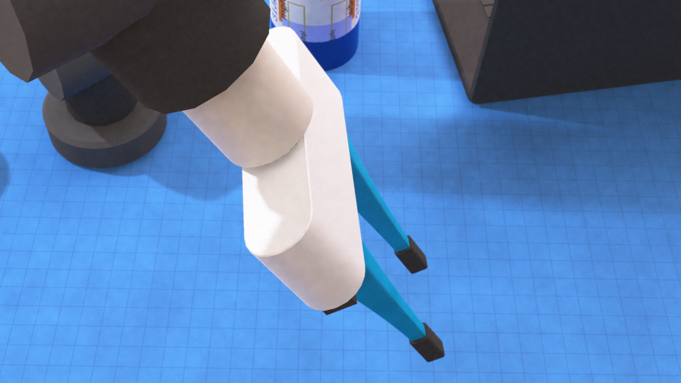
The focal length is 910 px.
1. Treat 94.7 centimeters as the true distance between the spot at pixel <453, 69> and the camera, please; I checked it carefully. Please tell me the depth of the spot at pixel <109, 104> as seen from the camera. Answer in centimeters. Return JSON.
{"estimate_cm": 82.3}
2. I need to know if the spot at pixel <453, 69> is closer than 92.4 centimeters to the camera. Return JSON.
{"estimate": false}
